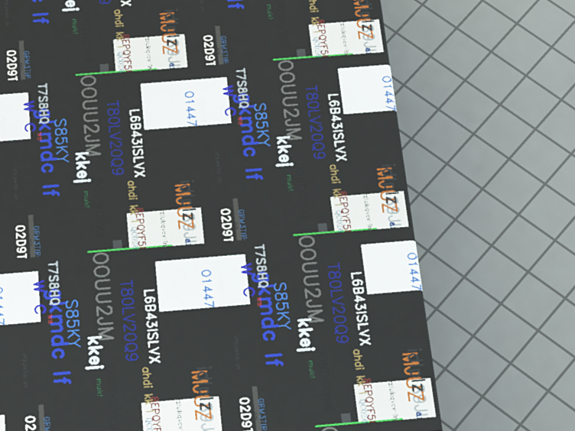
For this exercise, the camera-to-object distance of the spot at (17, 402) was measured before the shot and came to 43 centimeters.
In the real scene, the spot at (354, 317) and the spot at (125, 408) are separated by 5 centimeters, point to point.
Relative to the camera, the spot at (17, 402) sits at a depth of 43 centimeters.
